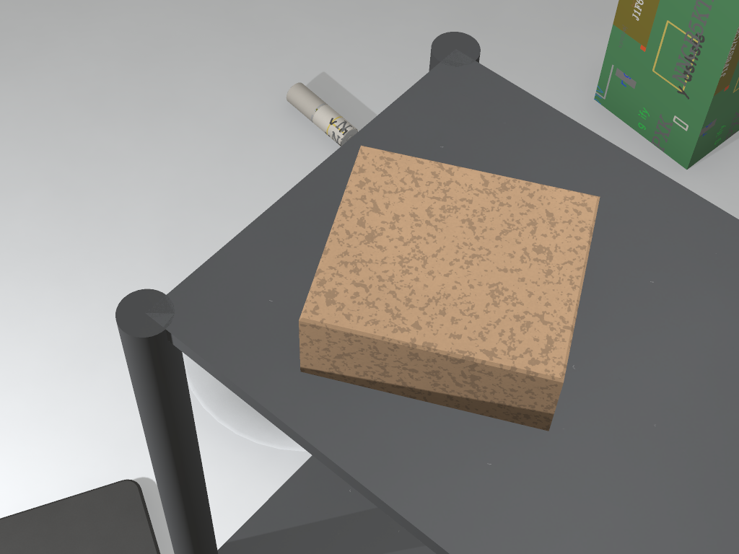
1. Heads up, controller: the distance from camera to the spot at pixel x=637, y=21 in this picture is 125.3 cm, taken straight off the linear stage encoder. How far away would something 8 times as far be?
That would be 1002.4 cm.
